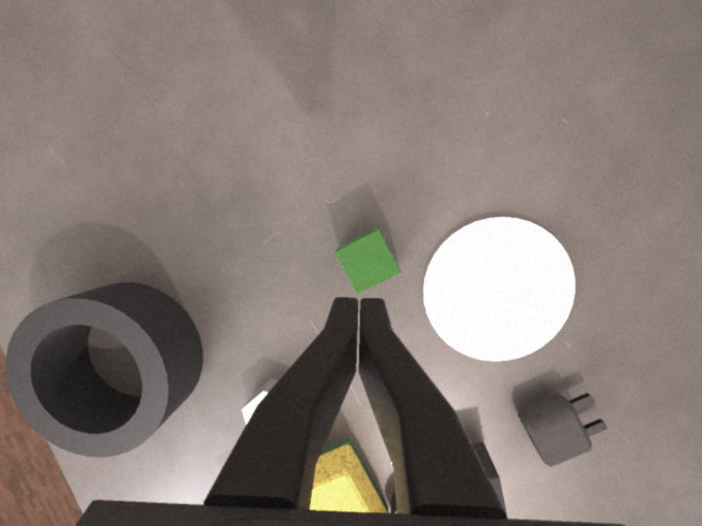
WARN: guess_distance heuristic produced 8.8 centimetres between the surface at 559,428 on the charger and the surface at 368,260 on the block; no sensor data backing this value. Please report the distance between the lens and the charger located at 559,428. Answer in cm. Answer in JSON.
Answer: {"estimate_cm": 24.4}
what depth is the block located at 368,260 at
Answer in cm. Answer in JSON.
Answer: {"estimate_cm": 22.7}
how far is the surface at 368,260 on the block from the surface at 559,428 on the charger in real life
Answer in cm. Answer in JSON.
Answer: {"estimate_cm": 17.3}
